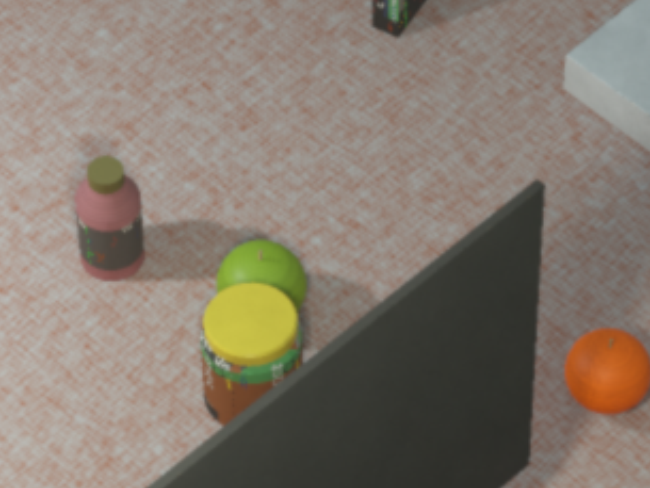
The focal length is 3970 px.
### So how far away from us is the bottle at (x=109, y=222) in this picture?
323 centimeters

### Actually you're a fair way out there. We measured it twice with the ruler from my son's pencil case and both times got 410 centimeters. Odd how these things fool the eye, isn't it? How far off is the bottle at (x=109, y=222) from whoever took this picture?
410 centimeters

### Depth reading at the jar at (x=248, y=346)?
396 centimeters

